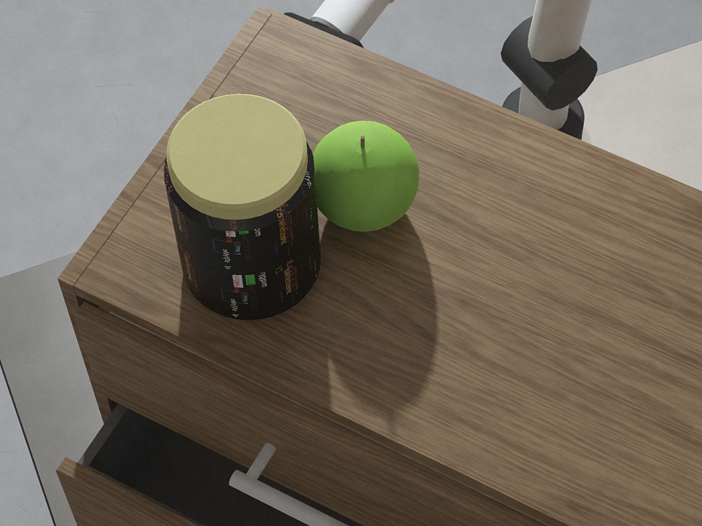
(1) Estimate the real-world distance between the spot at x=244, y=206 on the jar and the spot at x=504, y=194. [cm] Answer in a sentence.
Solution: The distance is about 22.2 centimetres.
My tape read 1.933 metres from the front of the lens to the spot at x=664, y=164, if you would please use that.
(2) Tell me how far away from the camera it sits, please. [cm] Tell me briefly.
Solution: Depth: 193.3 centimetres.
